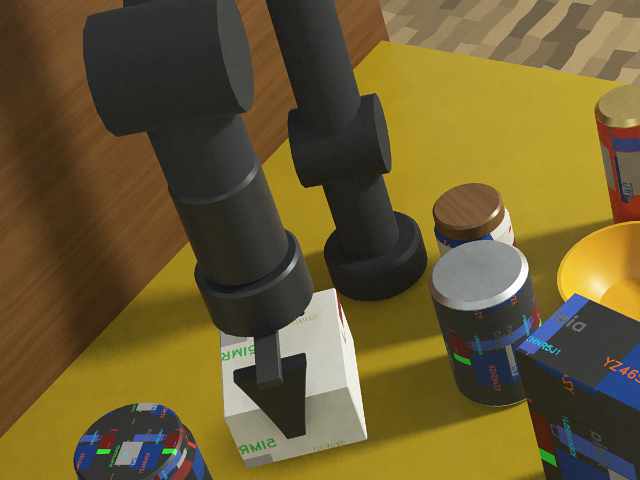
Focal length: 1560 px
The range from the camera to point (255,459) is 91.3 cm.
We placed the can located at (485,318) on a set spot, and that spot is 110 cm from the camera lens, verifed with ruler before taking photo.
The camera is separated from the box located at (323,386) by 87.6 cm.
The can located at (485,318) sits 110 cm from the camera.
